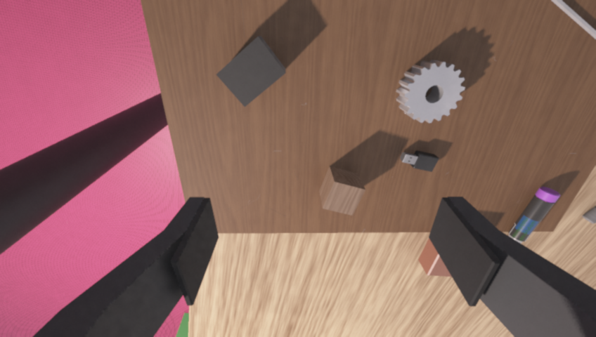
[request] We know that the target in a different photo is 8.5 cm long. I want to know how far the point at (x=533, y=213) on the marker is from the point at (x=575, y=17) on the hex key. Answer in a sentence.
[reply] As the crow flies, the point at (x=533, y=213) on the marker to the point at (x=575, y=17) on the hex key is 17.7 cm.
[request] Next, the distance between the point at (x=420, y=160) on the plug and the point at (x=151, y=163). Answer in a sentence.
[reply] Measured in 3D, the distance from the point at (x=420, y=160) on the plug to the point at (x=151, y=163) is 129.2 cm.
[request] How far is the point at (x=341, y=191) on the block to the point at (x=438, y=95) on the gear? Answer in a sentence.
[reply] The straight-line distance between the point at (x=341, y=191) on the block and the point at (x=438, y=95) on the gear is 10.8 cm.
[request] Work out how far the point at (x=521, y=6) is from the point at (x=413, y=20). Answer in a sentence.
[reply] Measured in 3D, the distance from the point at (x=521, y=6) to the point at (x=413, y=20) is 7.7 cm.
